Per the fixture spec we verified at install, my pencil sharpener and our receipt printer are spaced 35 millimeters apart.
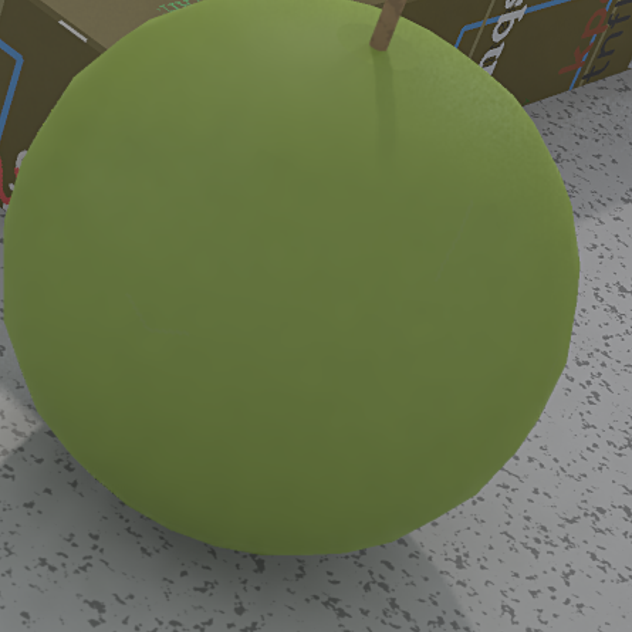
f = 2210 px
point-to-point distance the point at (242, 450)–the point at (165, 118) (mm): 43
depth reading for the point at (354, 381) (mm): 271
